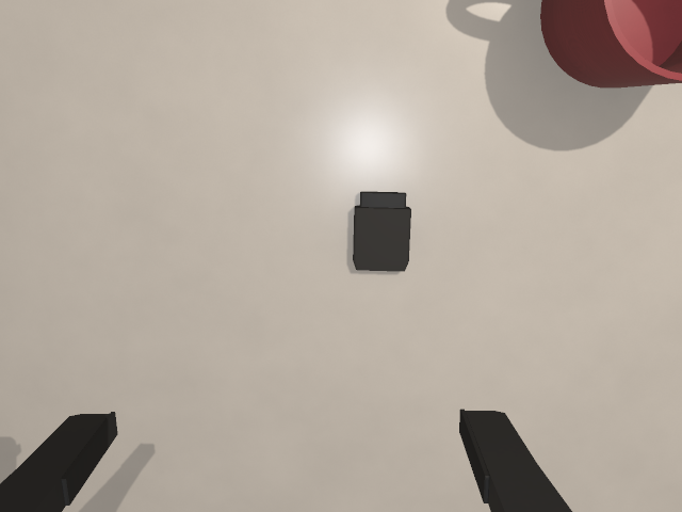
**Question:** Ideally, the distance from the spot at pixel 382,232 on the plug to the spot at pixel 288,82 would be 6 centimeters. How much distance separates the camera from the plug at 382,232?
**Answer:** 37.4 centimeters

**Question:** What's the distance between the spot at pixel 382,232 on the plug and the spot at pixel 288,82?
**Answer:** 10.7 centimeters

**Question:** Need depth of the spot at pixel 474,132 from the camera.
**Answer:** 36.9 centimeters

